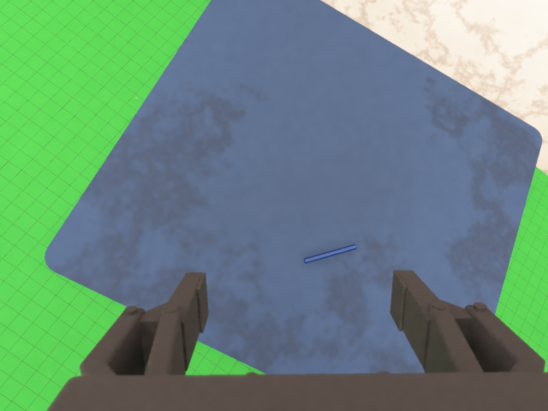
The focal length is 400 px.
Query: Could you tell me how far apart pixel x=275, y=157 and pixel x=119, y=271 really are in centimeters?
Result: 11.5
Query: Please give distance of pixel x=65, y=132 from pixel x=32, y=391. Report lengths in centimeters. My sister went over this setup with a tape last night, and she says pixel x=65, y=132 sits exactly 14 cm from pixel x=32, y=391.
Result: 14
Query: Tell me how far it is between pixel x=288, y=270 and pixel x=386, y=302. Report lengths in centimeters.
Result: 6.7
